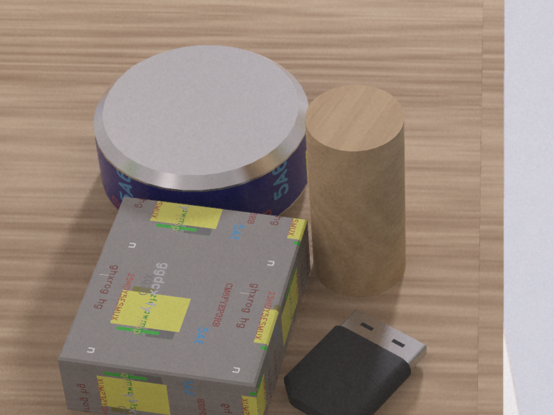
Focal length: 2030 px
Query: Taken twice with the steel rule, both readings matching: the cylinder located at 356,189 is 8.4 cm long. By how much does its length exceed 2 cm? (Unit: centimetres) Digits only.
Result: 6.4
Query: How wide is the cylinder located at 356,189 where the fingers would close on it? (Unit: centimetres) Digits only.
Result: 3.5
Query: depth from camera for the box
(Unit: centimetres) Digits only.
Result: 73.3
